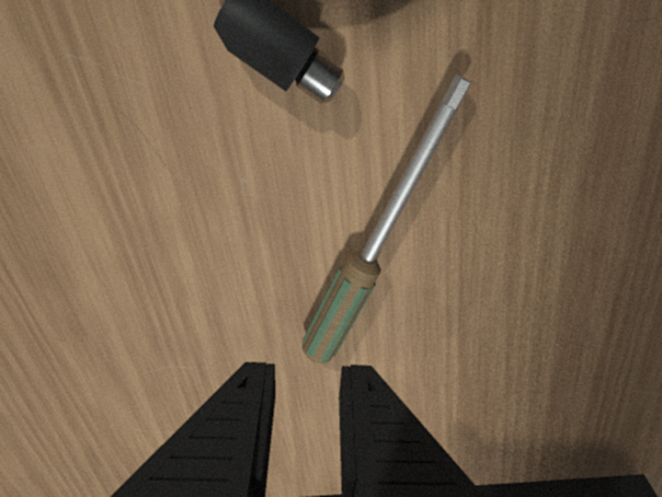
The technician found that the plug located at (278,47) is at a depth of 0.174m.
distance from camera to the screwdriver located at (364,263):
0.232m
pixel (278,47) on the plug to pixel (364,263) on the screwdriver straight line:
0.107m
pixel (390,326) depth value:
0.273m
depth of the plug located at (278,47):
0.174m
